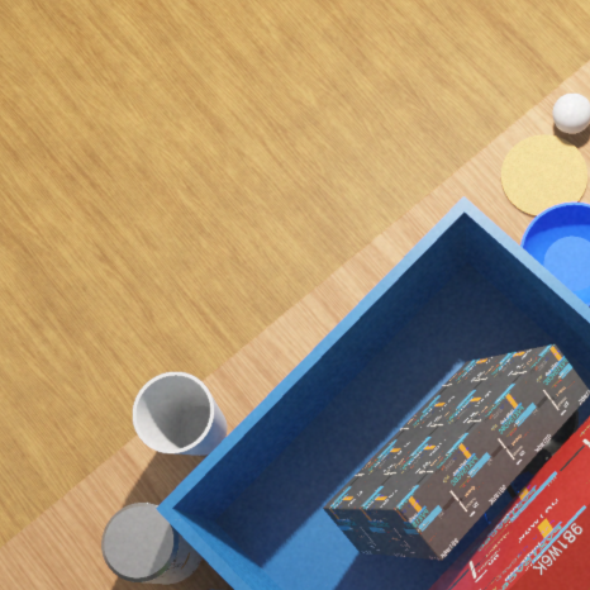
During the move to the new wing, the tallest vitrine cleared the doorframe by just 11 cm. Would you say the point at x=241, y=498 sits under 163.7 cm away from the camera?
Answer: Yes.
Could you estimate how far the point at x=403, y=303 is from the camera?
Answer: About 116.1 cm.
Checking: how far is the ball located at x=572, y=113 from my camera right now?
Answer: About 122.9 cm.
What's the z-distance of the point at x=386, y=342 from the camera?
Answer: About 122.9 cm.
